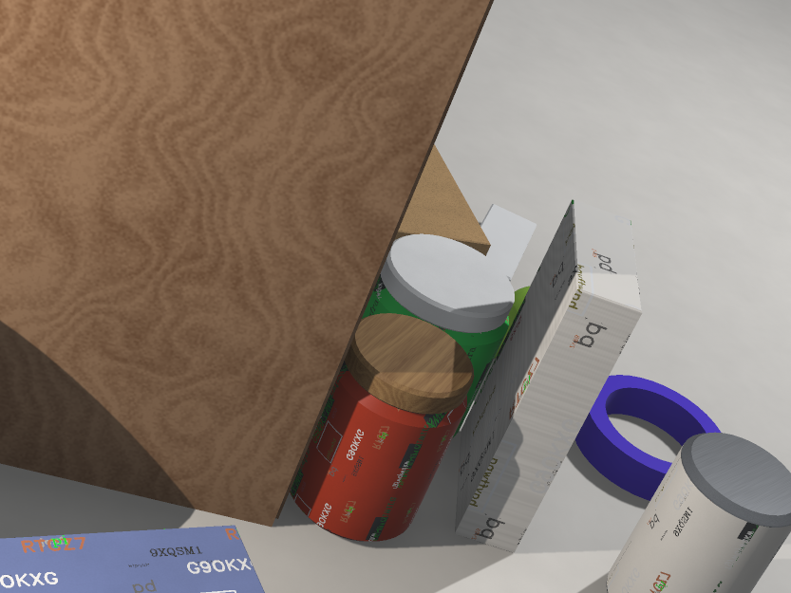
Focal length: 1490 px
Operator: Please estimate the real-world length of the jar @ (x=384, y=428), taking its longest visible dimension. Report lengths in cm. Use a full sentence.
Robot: The overall length of the jar @ (x=384, y=428) works out to 12.6 cm.
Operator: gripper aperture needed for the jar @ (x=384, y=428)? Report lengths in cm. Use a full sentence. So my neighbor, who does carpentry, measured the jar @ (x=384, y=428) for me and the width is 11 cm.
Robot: The jar @ (x=384, y=428) measures 11 cm across.
